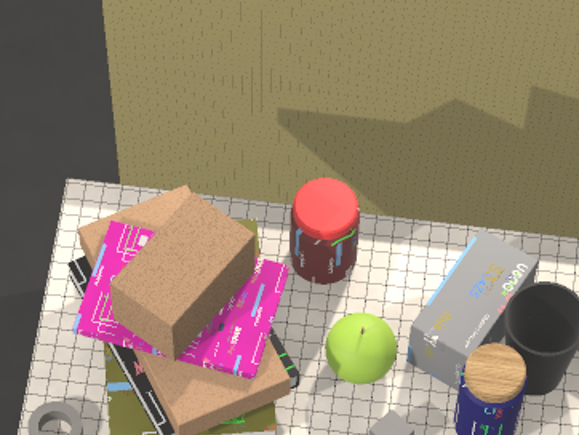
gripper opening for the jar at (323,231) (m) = 0.06
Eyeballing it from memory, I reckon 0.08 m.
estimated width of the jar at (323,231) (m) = 0.06
